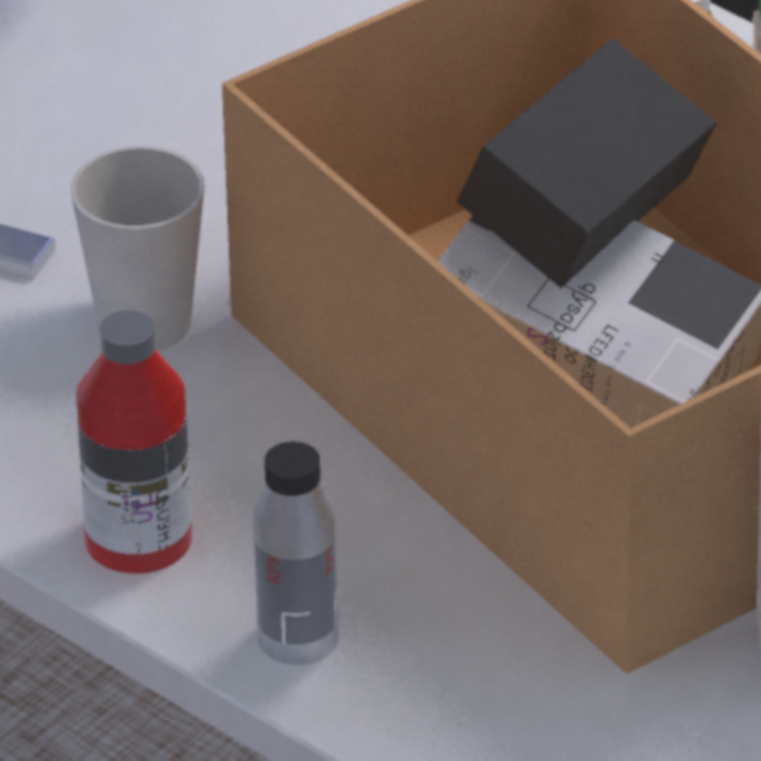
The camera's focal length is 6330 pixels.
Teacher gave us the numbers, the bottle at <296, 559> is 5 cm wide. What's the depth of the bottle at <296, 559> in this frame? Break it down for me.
Actual size ≈ 5.0 cm (given)
Endpoints: (255, 554), (335, 551)
Apparent size = √((335 - 255)² + (554 - 551)²) = 80 px
Distance = focal length × actual size / apparent size = 6330 × 5.0 / 80 = 395.6 cm
